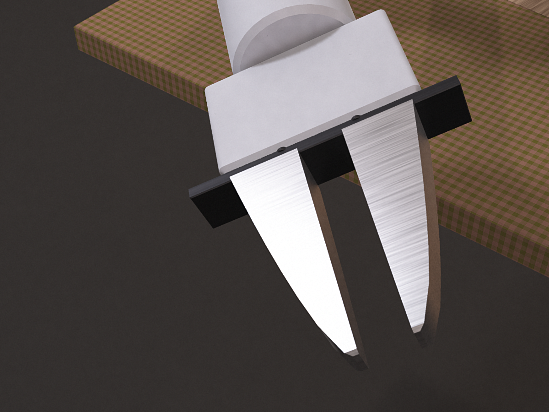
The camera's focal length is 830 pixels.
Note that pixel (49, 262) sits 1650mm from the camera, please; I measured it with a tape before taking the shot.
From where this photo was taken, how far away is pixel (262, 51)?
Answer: 418mm
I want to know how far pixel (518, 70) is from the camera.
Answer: 783mm
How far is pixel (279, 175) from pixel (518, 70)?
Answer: 489mm
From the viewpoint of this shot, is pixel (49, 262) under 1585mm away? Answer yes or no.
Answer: no
